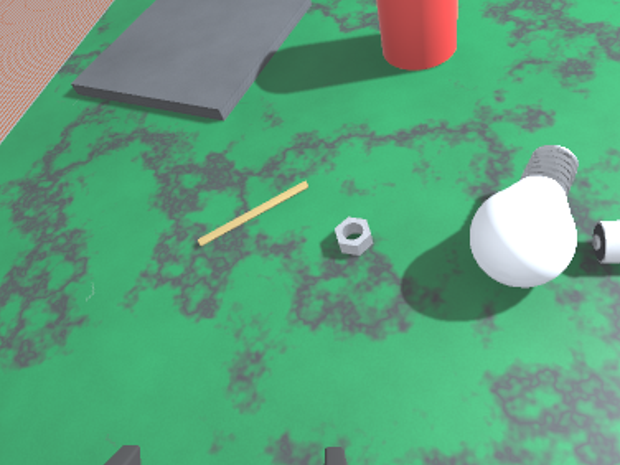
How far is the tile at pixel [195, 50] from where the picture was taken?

Roughly 30.4 centimeters.

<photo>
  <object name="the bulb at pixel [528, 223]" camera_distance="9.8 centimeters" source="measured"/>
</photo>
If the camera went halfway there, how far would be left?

That would be 4.9 centimeters.

